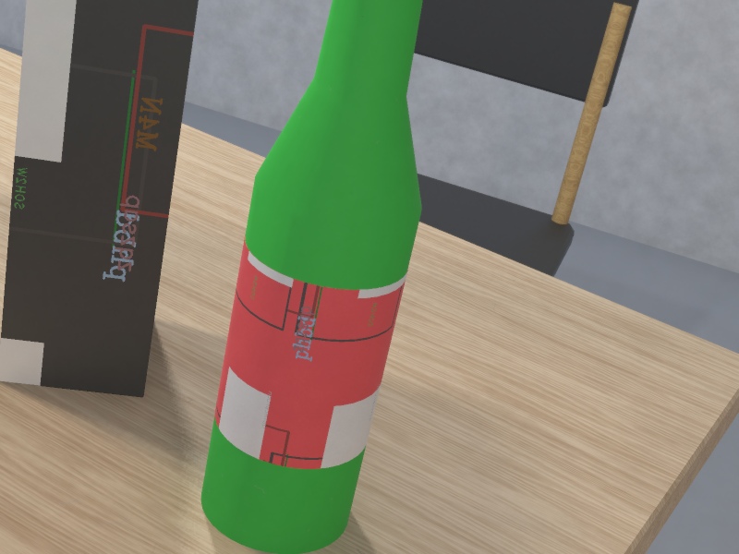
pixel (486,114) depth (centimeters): 324.2
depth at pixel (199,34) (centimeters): 343.2
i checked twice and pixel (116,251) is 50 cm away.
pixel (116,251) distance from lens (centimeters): 50
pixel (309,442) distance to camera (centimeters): 43.6
